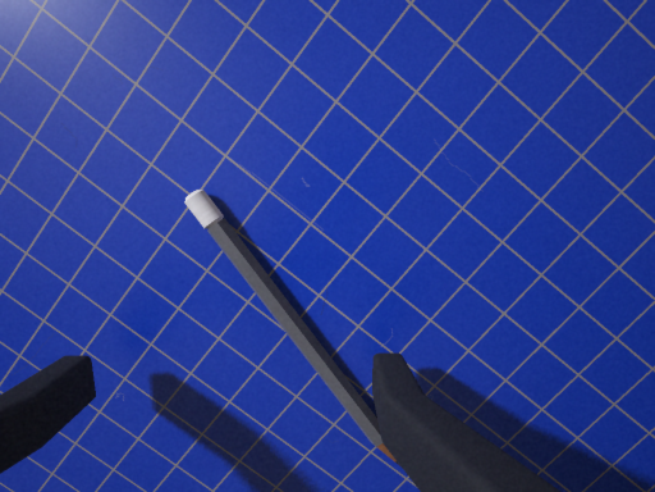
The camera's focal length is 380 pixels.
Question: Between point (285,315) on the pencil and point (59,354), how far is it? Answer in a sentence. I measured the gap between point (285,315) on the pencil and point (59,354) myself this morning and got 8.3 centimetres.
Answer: From point (285,315) on the pencil to point (59,354) it is 8.3 centimetres.

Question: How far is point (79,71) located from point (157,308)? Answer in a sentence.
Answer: The direct distance between point (79,71) and point (157,308) works out to 7.7 centimetres.

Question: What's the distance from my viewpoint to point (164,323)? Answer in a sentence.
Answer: The depth of point (164,323) is 12.9 centimetres.

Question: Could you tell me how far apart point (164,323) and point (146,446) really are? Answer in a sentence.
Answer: From point (164,323) to point (146,446) it is 4.9 centimetres.

